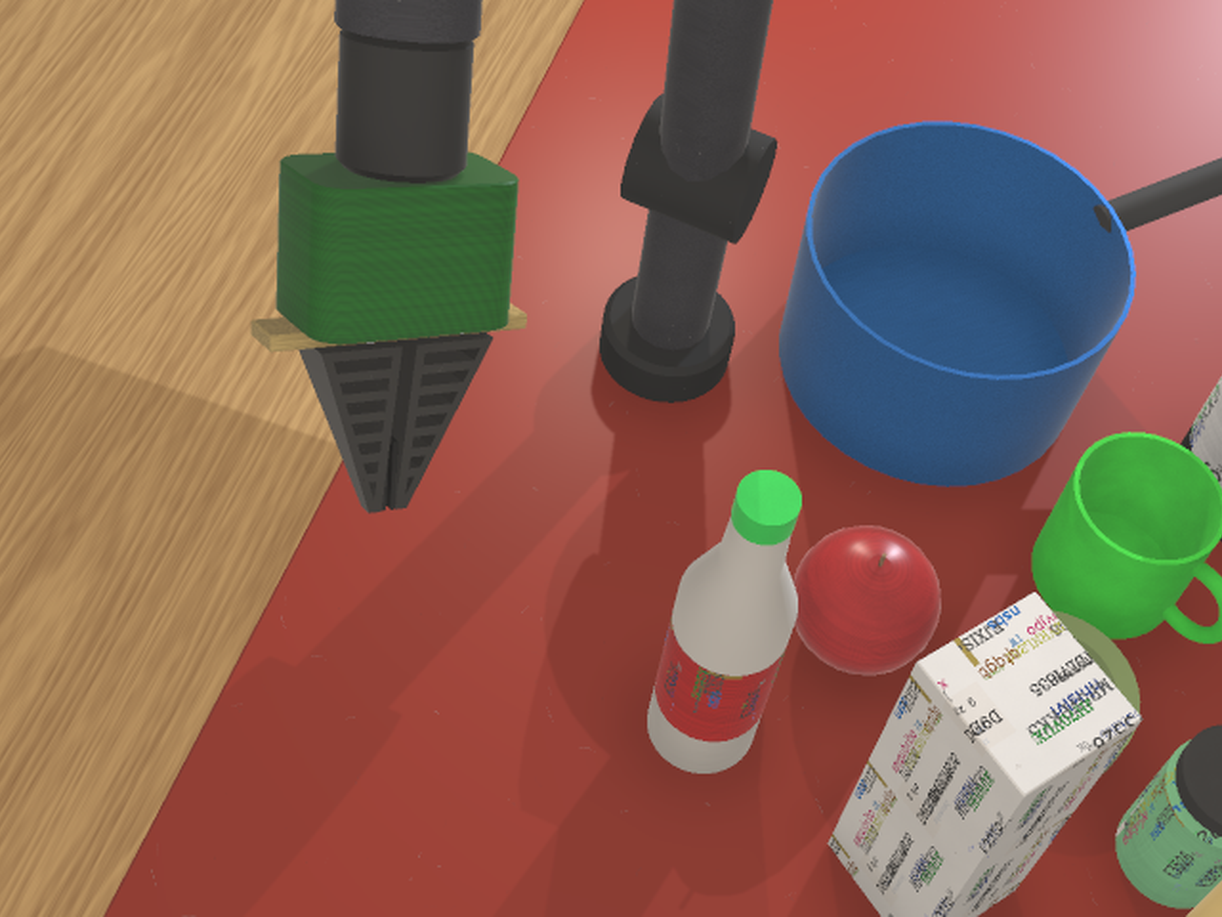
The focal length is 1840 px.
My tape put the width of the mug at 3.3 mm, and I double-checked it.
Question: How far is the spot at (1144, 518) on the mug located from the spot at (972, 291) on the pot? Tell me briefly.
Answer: 199 mm or so.

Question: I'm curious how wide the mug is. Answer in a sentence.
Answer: That 3.3 mm doesn't fit this picture. I'd estimate 103 mm.

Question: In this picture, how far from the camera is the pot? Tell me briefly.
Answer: Depth: 1219 mm.

